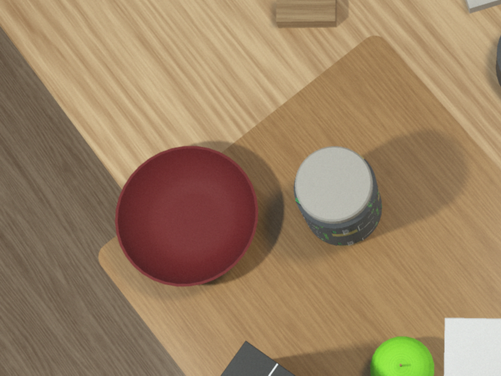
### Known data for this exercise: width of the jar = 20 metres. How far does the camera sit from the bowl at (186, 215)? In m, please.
approx. 1.49 metres

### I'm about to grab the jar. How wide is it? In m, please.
I think there's been a mix-up: it looks like 0.09 metres, not 20 metres.

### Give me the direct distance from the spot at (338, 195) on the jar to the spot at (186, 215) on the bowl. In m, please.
approx. 0.22 metres

